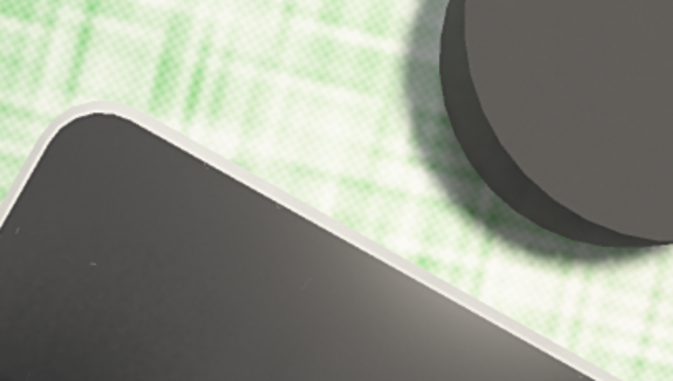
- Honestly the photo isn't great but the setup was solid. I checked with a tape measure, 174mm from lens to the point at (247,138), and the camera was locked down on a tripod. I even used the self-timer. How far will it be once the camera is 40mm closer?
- 134mm.
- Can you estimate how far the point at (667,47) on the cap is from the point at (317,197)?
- 55mm.
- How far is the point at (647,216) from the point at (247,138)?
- 60mm.
